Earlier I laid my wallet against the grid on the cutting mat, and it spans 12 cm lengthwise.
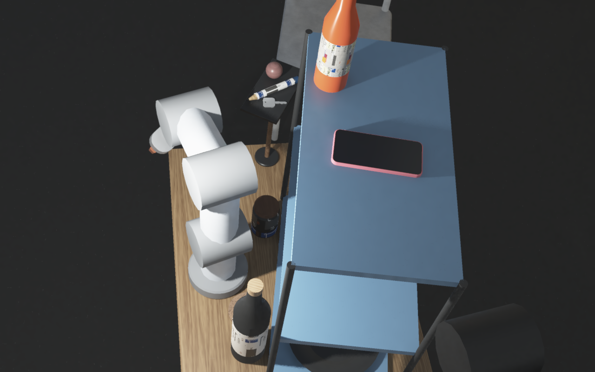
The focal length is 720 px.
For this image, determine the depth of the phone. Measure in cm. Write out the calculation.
True size ≈ 15.2 cm
Edge pixels: (333, 146), (422, 160)
Apparent size = √((422 − 333)² + (160 − 146)²) = 90 px
Depth = focal length × true size / apparent size = 720 × 15.2 / 90 = 121.6 cm
